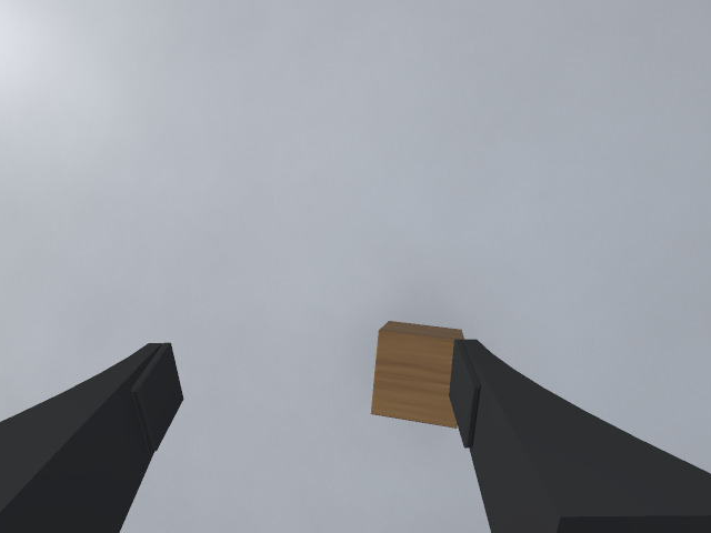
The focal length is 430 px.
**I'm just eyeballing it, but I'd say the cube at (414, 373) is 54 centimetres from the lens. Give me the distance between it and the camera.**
14.2 centimetres

